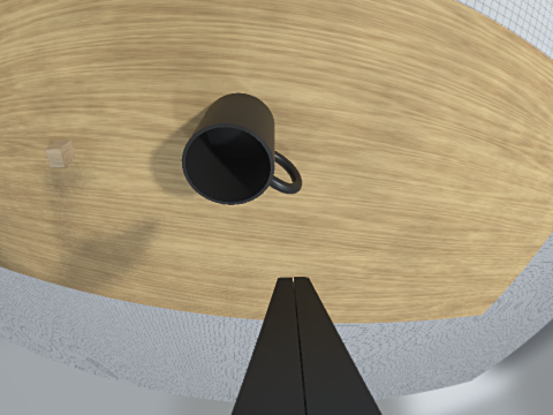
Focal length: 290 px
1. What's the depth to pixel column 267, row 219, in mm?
Maybe 358mm.
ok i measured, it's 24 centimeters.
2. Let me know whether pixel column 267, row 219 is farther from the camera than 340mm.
no
